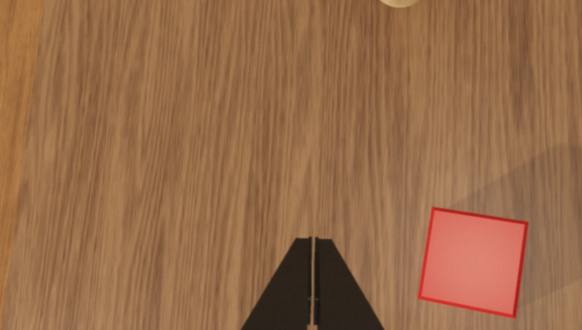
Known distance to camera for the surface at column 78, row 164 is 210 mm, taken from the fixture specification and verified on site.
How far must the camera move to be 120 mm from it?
90 mm
